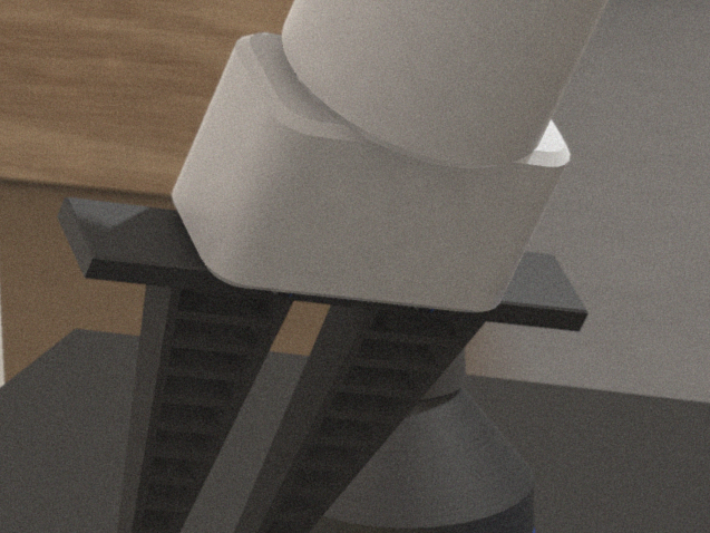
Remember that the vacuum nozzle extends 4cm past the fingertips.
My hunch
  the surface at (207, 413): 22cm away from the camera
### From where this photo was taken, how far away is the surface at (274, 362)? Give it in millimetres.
1412

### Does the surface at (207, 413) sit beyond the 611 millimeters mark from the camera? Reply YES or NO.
YES

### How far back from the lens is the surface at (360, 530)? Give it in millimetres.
1033

